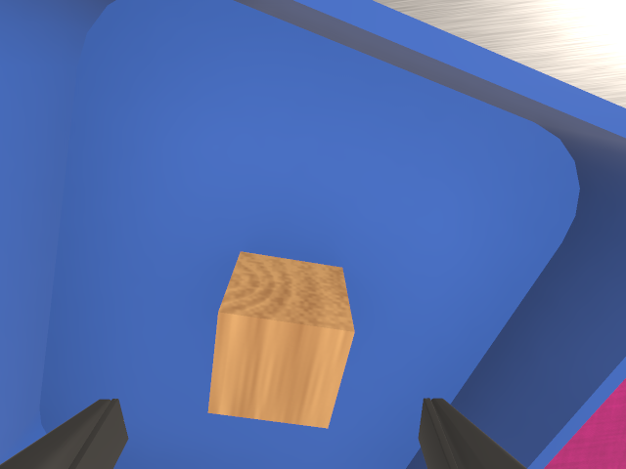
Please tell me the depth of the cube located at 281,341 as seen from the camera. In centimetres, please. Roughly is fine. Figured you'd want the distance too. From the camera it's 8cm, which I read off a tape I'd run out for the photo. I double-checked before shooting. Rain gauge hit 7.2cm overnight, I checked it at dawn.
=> 8
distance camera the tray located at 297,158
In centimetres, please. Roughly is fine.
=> 9
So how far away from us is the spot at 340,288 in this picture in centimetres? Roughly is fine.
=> 9
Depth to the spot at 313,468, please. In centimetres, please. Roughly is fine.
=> 14
